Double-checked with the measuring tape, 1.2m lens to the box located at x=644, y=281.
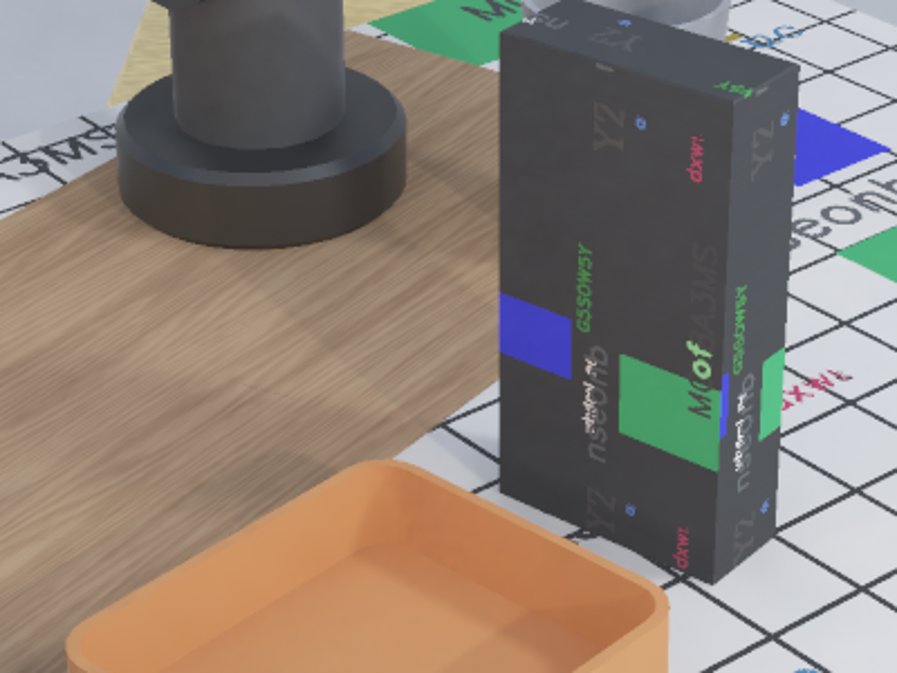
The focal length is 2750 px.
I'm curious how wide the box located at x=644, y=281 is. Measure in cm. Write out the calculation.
Depth = 120.0 cm (your figure)
Opposite edges: (501, 283), (785, 298)
Apparent size = sqrt((785 - 501)^2 + (298 - 283)^2) = 284 px
Real size = depth * apparent size / focal length = 120.0 * 284 / 2750 = 12.4 cm
